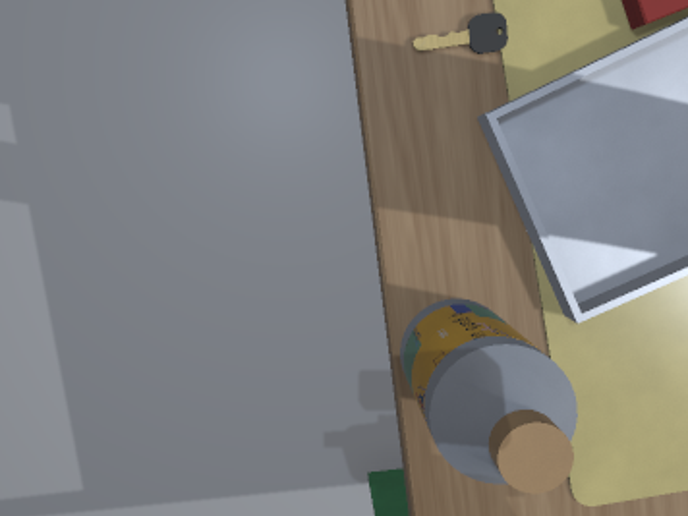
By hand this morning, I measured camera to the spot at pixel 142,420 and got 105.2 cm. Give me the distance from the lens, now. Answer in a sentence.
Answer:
The camera depth at the spot at pixel 142,420 is 105.2 cm.
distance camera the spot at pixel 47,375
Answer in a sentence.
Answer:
The distance from the camera to the spot at pixel 47,375 is 103.1 cm.
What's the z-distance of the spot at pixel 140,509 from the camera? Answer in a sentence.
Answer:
The range from the camera to the spot at pixel 140,509 is 107.7 cm.
